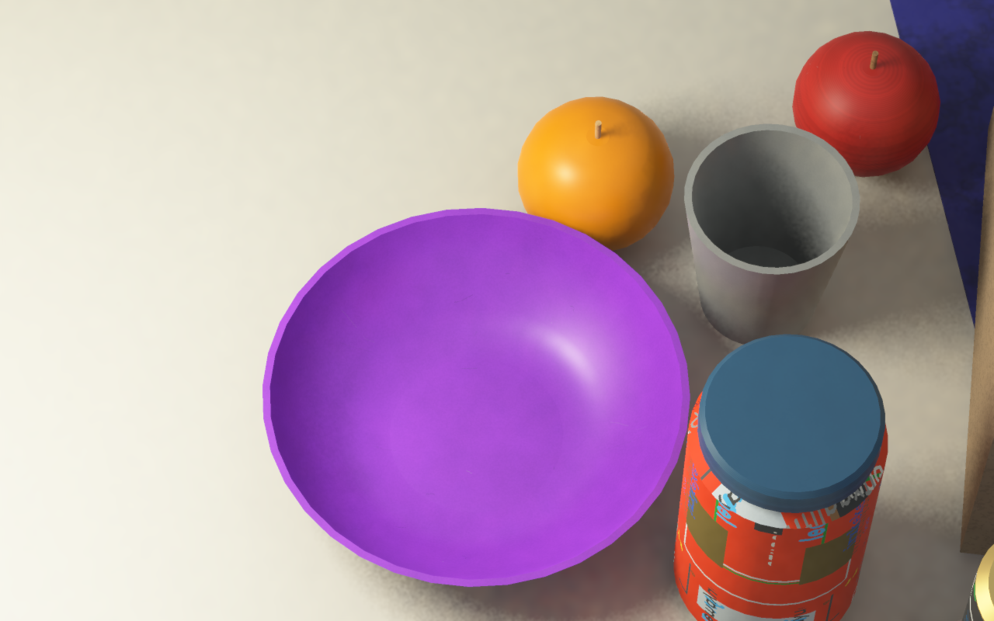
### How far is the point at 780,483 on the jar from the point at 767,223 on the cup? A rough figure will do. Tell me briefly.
Straight line: 8 inches.

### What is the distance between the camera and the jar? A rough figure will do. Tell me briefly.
Looks like 46 inches.

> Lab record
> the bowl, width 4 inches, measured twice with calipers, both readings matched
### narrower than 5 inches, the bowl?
Yes.

